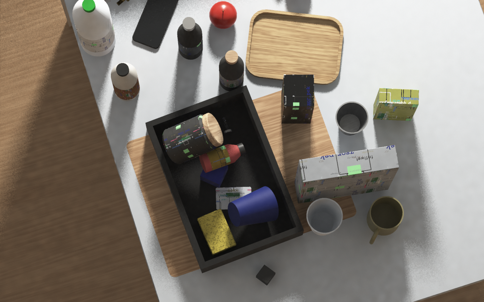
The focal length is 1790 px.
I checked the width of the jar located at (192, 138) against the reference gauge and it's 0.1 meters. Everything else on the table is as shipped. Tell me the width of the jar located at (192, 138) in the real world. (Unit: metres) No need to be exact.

0.1

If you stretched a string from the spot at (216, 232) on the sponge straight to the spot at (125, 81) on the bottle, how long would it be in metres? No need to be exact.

0.5

